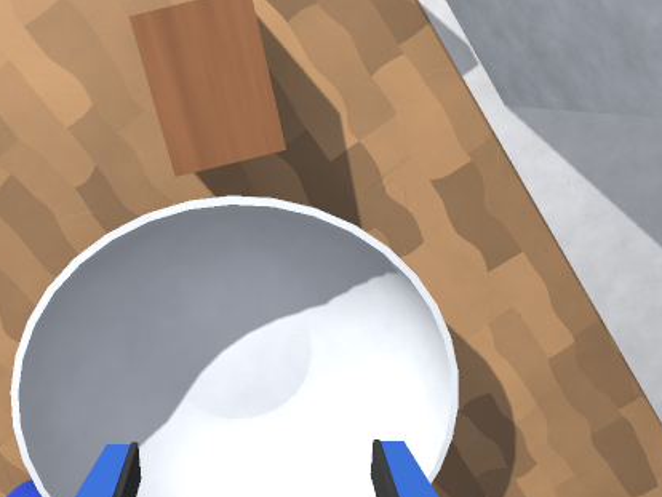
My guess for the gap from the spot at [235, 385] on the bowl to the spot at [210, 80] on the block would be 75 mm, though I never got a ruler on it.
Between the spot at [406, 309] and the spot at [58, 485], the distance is 174 mm.
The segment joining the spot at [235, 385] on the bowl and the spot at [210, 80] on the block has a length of 158 mm.
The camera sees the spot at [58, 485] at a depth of 234 mm.
